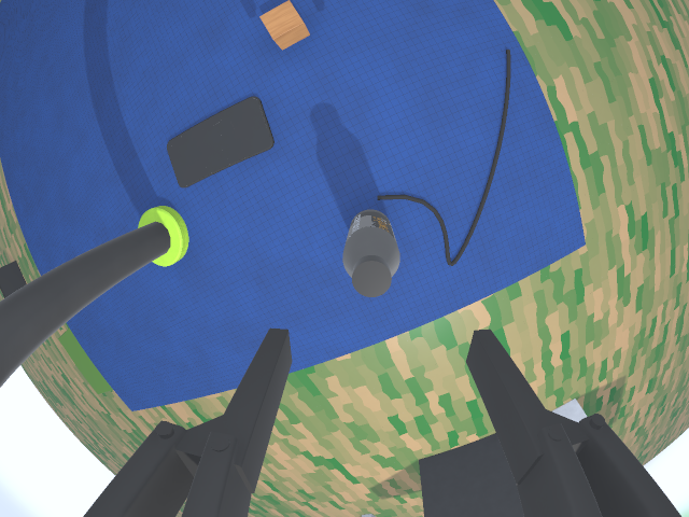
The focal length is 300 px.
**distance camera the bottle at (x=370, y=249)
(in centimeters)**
24 centimetres

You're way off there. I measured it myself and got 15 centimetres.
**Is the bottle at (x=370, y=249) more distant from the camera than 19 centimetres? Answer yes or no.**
no

